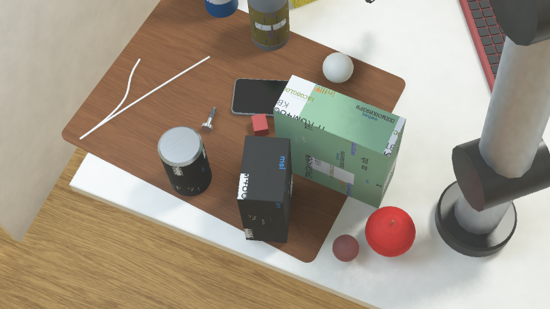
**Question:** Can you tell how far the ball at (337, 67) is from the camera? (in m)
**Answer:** ~1.233 metres.

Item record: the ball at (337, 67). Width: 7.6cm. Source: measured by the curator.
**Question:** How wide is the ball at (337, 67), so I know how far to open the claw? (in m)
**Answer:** 0.076 metres.

